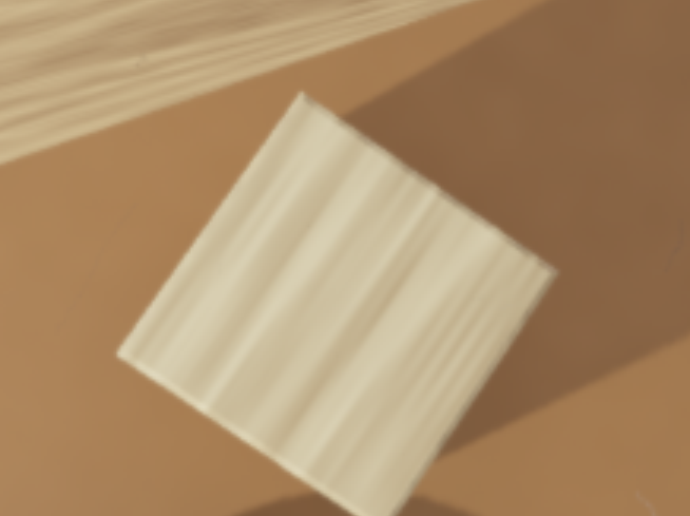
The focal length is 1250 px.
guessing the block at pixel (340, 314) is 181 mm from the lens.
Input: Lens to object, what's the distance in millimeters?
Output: 206 mm
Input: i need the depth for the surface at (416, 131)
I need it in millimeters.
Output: 263 mm
